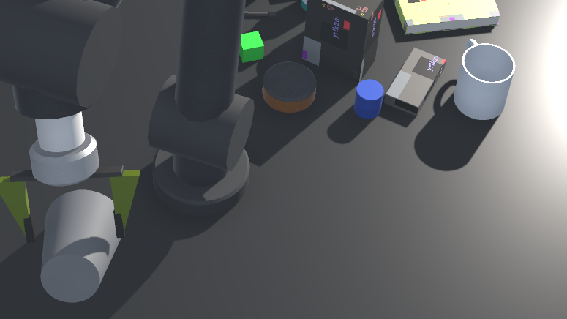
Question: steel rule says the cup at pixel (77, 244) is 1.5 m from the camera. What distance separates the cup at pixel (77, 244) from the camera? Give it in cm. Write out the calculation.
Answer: Depth = 150.0 cm, as given
There's nothing to calculate: the depth is 150.0 cm.
